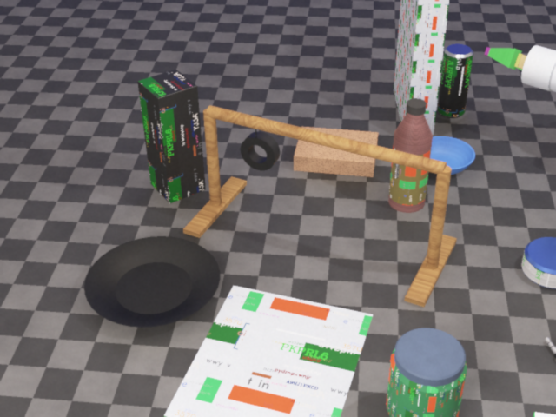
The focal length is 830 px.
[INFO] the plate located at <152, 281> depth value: 123 cm.
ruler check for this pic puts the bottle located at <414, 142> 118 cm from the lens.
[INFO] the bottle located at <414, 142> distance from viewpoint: 118 cm.
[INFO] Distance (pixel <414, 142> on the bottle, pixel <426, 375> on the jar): 41 cm.
